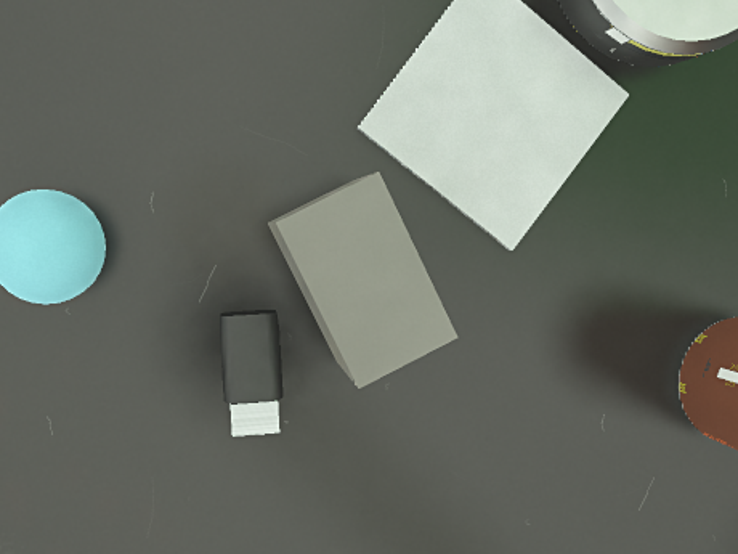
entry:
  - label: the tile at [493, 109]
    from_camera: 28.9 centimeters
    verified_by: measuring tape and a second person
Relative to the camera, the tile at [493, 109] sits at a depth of 28.9 centimeters.
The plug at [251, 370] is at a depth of 27.1 centimeters.
